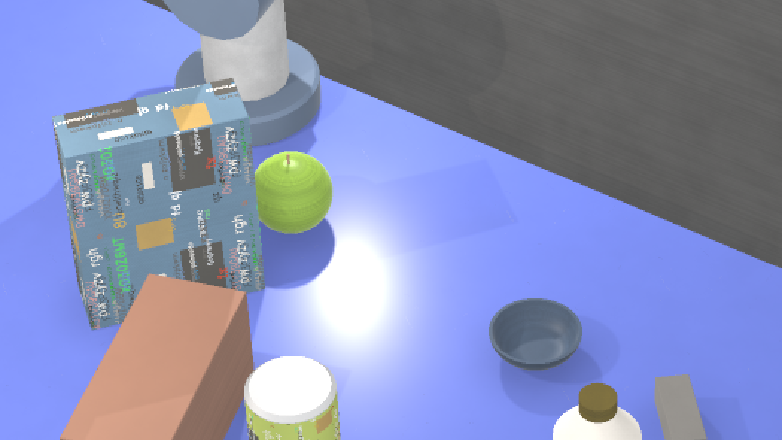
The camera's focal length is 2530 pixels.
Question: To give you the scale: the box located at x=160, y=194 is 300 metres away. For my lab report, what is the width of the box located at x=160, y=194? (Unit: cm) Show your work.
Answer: 300 metres can't be right, so I'll go by the picture.
Distance from the camera ~ 216.3 cm
Opposite edges: (69, 223), (254, 183)
Span in pixels = sqrt((254 - 69)**2 + (223 - 183)**2) = 189 px
Actual span = distance from the camera * span in pixels / focal length = 216.3 * 189 / 2530 = 16.2 cm
